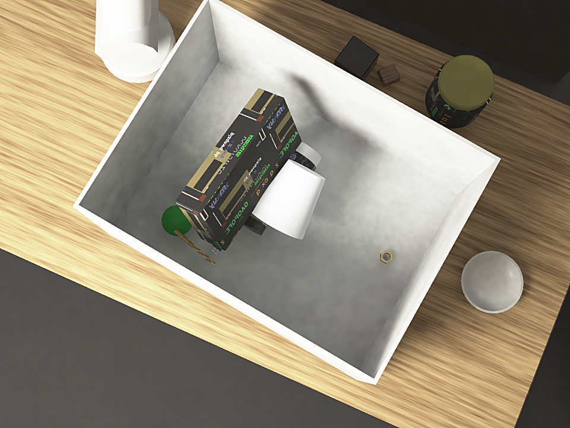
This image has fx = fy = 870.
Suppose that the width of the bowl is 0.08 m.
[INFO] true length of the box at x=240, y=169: 0.18 m
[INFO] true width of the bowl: 0.08 m
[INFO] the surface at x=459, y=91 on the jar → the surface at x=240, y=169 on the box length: 0.31 m
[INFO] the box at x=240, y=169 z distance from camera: 1 m
